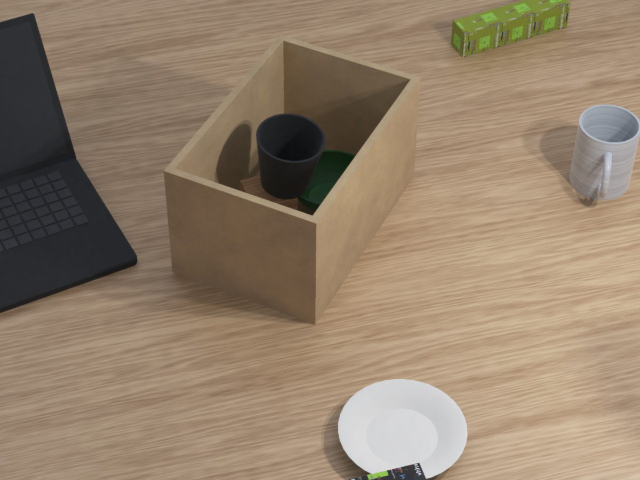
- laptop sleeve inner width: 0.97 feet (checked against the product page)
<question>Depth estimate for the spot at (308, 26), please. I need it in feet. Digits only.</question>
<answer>7.2</answer>
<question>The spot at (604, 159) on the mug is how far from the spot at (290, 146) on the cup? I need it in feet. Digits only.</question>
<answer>1.3</answer>
